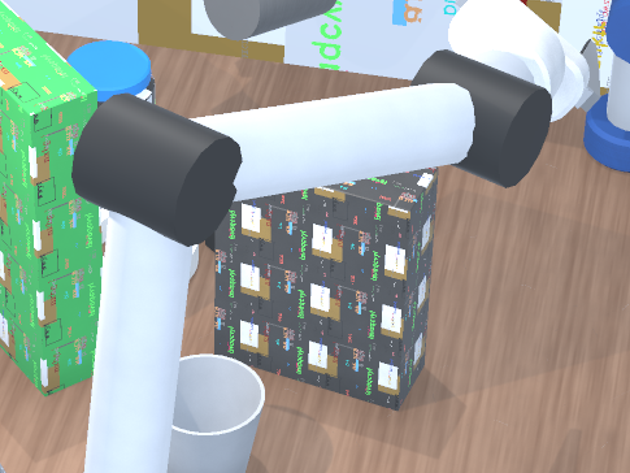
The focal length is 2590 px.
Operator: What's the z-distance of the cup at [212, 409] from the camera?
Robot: Estimated at 2.01 m.
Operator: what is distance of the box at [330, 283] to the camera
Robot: About 2 m.
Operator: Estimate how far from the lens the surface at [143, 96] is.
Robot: Estimated at 2.17 m.
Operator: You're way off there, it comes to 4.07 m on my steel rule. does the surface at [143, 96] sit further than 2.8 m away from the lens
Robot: yes
